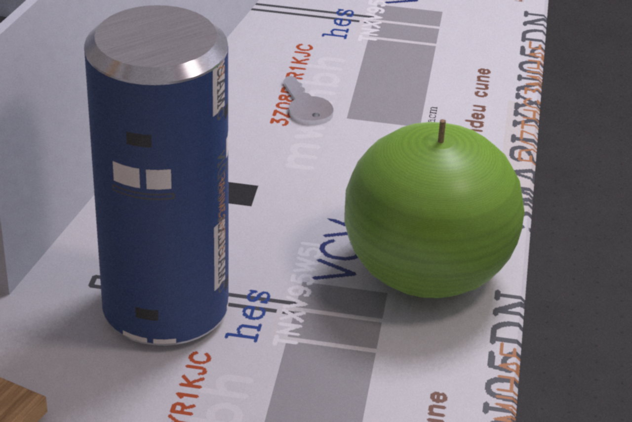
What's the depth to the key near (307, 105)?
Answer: 74.5 centimeters
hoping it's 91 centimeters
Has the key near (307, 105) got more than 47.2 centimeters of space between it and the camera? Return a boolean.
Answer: true
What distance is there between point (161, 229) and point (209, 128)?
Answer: 4.6 centimeters
